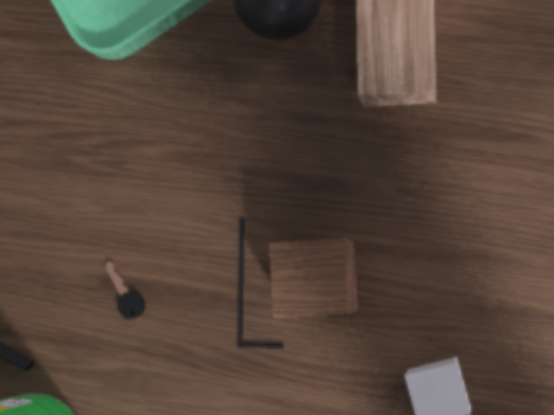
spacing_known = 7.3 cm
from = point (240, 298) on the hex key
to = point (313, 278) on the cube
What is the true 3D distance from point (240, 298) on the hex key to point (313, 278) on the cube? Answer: 7.3 cm
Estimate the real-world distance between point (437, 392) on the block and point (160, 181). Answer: 23.3 cm
